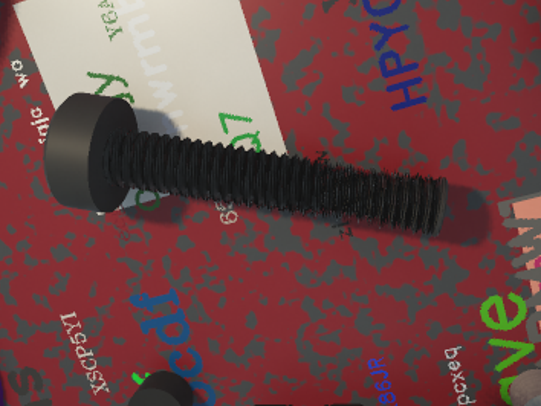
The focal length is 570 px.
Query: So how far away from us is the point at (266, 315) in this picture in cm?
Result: 22 centimetres
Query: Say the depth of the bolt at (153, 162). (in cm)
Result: 18.2 centimetres
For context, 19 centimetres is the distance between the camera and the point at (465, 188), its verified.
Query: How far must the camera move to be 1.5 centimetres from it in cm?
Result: 17.5 centimetres
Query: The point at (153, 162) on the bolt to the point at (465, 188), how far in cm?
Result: 10.2 centimetres
